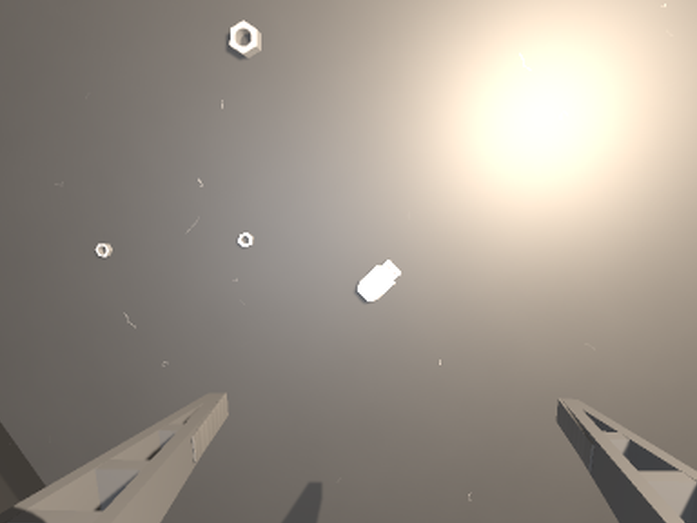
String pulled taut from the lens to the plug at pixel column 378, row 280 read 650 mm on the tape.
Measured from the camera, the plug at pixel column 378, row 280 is 650 mm away.
